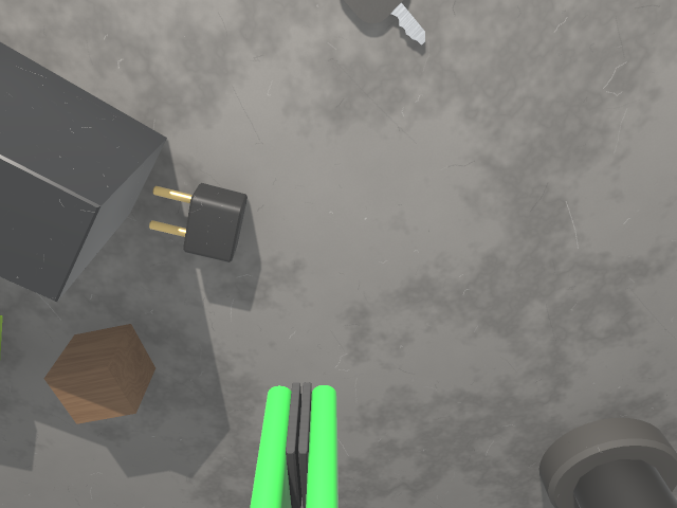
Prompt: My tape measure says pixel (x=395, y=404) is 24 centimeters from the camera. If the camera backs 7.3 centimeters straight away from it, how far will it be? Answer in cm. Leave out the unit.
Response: 31.3

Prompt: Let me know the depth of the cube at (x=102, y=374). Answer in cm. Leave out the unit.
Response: 19.2

